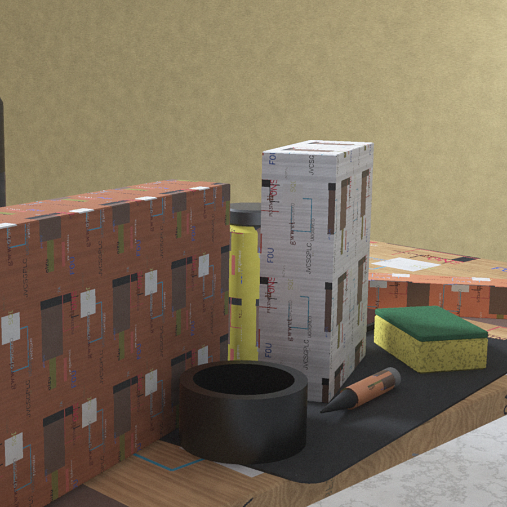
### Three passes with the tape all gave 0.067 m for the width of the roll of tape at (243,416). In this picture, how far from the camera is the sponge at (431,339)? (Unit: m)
About 0.66 m.

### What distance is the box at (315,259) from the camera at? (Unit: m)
About 0.588 m.

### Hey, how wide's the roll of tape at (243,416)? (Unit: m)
0.067 m.

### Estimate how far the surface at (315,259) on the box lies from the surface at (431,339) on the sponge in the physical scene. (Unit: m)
About 0.121 m.

